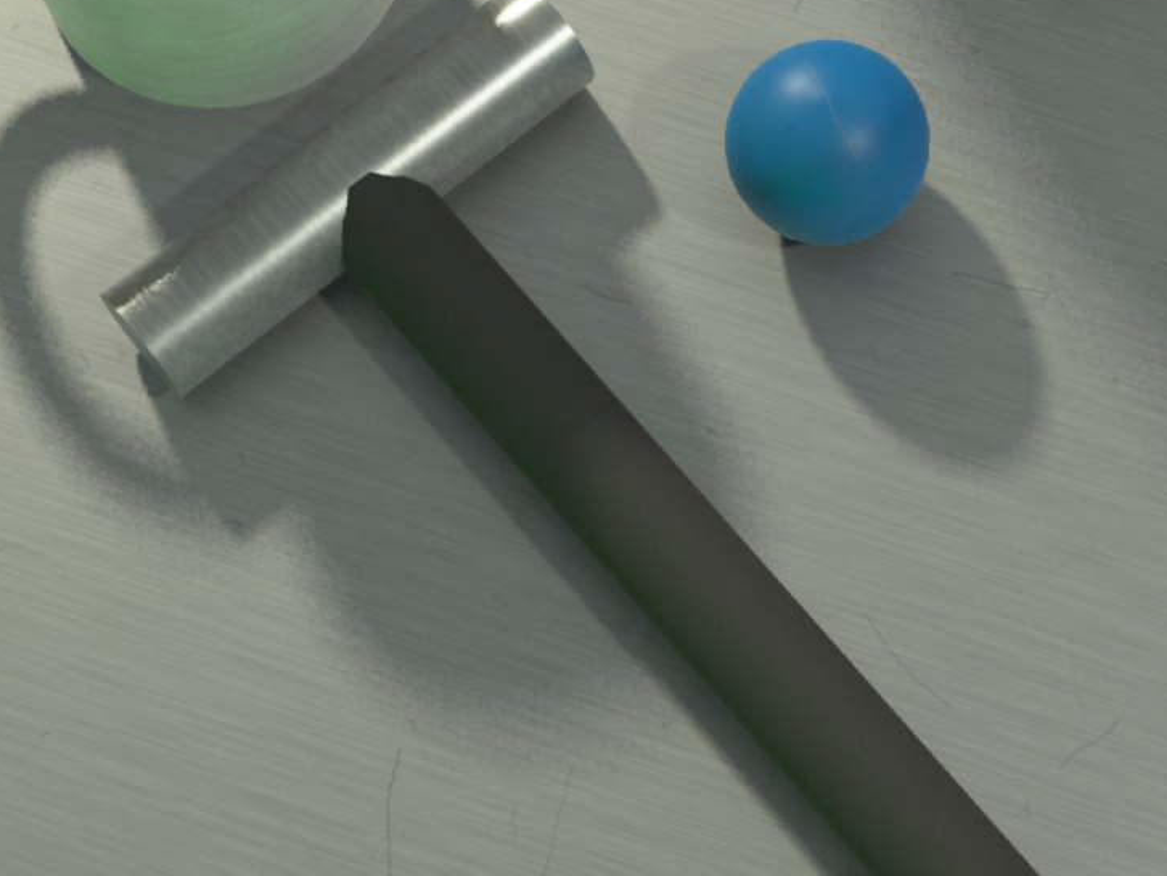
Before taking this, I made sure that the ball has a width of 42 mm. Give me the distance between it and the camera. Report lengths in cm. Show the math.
Real size = 4.2 cm (as stated)
Edges: (725, 143), (928, 143)
Apparent size = 928 - 725 = 203 px
Focal length ≈ 3540 px
Distance from the camera = focal length · real size / apparent size = 3540 · 4.2 / 203 = 73.2 cm
